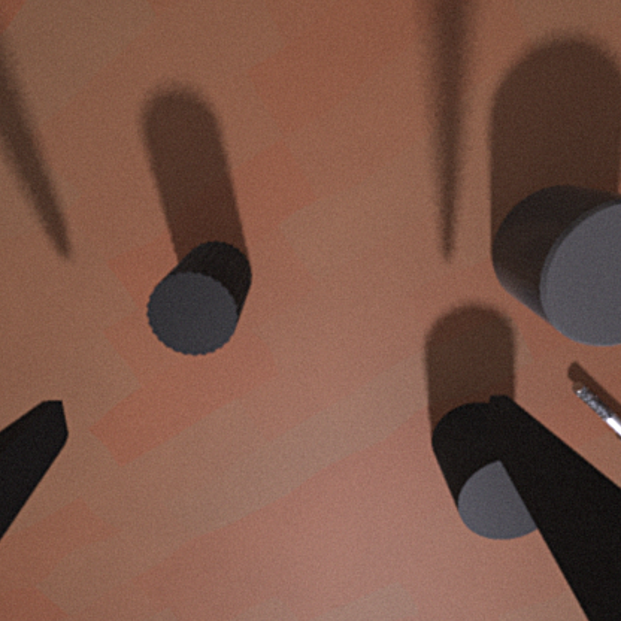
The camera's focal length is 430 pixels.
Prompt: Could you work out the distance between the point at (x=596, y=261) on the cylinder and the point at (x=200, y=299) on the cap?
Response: Measured point to point, the point at (x=596, y=261) on the cylinder and the point at (x=200, y=299) on the cap are 85 millimetres apart.

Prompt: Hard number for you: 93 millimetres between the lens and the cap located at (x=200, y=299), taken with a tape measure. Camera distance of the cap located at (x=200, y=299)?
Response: The distance between the lens and the cap located at (x=200, y=299) is 93 millimetres.

